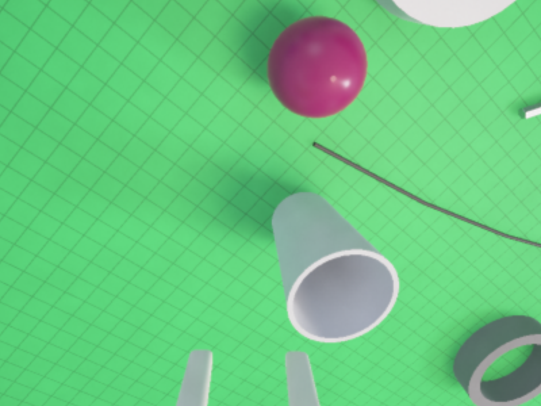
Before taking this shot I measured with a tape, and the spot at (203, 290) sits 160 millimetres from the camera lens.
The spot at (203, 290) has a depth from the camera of 160 millimetres.
